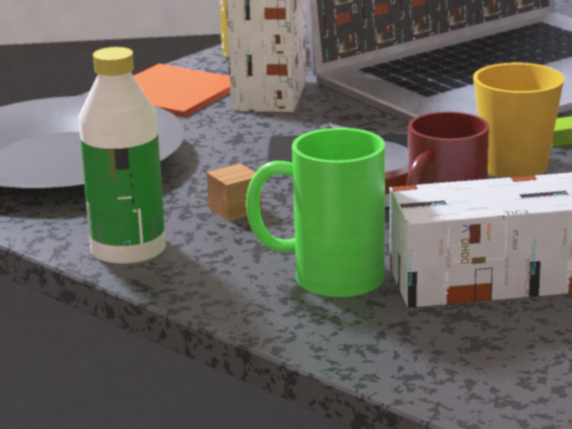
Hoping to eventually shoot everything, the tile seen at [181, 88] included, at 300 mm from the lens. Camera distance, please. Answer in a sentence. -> Seen from the camera, the tile seen at [181, 88] lies at a depth of 1553 mm.
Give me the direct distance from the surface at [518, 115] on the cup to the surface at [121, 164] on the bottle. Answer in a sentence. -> The surface at [518, 115] on the cup and the surface at [121, 164] on the bottle are 359 mm apart.
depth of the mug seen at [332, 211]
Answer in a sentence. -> The distance from the camera to the mug seen at [332, 211] is 1103 mm.
